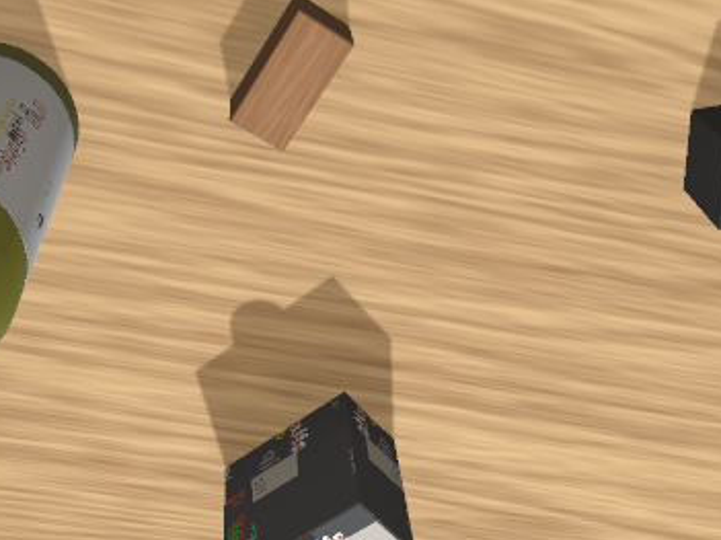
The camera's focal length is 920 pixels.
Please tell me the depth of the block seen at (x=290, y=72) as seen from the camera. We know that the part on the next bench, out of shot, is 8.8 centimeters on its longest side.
Somewhere near 37.4 centimeters.
